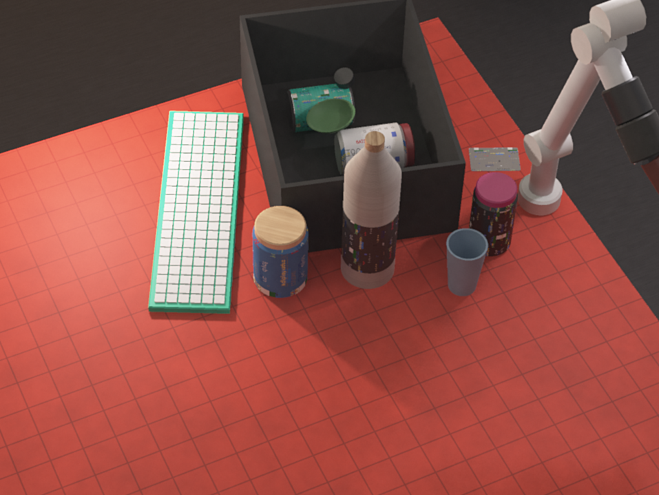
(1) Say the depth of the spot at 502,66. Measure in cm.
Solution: 416
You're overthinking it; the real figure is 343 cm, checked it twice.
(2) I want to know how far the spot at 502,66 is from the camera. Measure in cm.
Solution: 343
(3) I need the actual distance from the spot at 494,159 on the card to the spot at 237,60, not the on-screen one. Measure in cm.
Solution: 107
